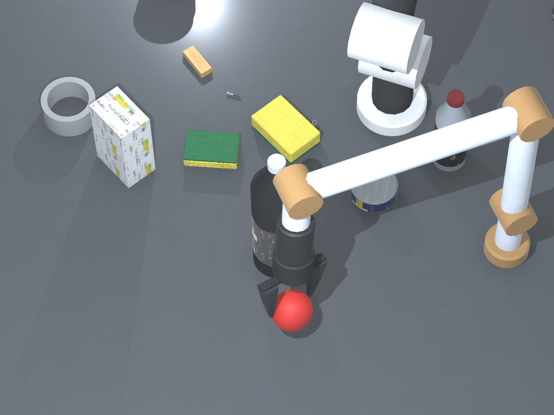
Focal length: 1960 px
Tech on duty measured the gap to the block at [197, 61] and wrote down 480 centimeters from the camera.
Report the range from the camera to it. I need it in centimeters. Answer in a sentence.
The camera sees the block at [197, 61] at a depth of 480 centimeters.
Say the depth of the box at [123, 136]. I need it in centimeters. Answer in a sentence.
The camera depth at the box at [123, 136] is 445 centimeters.
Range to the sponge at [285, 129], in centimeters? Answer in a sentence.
The camera sees the sponge at [285, 129] at a depth of 466 centimeters.
